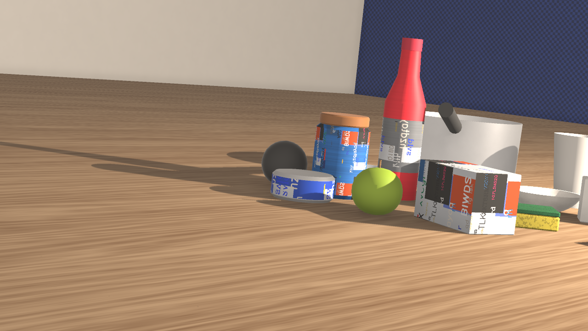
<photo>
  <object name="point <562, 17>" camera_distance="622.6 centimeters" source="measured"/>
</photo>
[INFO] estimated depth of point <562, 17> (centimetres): 622.6
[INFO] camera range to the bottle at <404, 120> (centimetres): 199.8
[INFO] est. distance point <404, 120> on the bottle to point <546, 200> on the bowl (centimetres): 30
